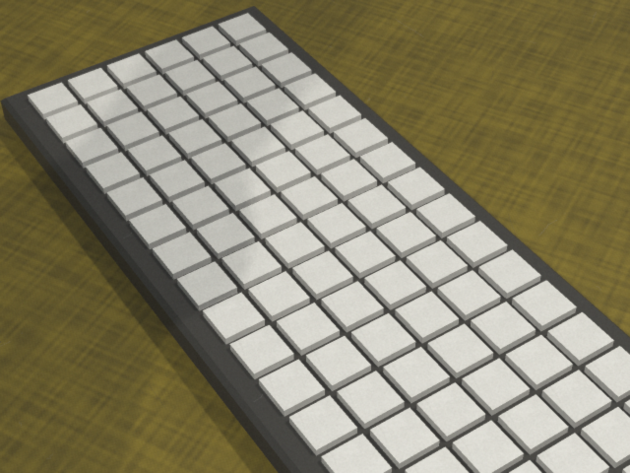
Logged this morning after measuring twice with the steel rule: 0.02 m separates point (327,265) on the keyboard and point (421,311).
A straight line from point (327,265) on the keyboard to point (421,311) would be 0.02 m long.
